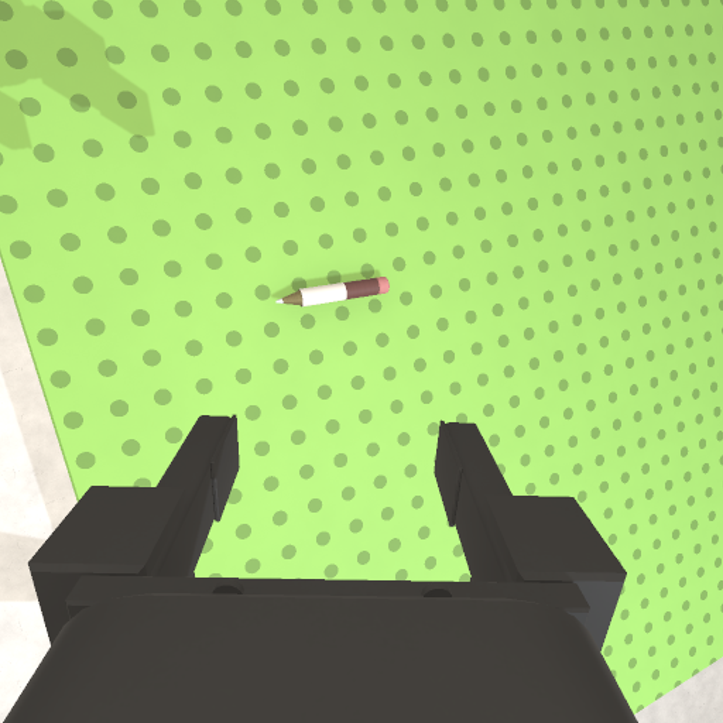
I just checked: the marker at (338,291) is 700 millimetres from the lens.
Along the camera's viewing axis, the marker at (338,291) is 700 millimetres out.
